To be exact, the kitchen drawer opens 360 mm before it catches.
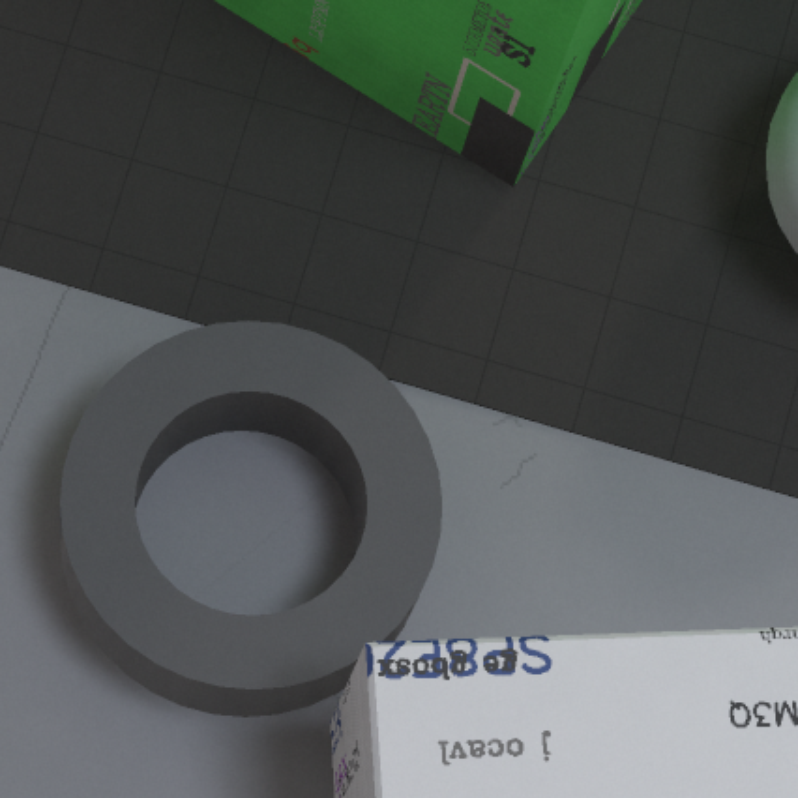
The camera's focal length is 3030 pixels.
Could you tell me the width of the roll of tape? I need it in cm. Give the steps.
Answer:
Distance from the camera ~ 41.6 cm
Opposite edges: (60, 518), (441, 518)
Apparent span = 441 - 60 = 381 px
True span = distance from the camera * apparent span / focal length = 41.6 * 381 / 3030 = 5.2 cm
